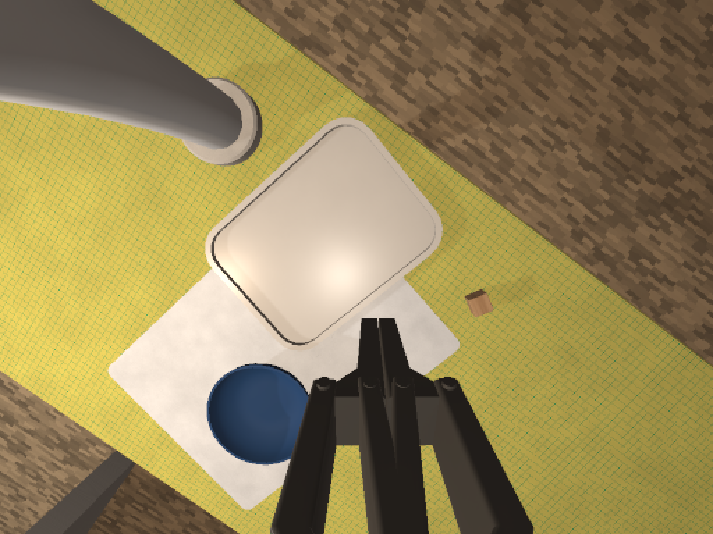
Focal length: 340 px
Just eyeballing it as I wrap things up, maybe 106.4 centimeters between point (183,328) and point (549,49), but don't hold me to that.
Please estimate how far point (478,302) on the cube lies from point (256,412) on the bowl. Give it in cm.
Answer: ~30.8 cm
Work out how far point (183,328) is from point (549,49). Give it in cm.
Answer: ~126.3 cm
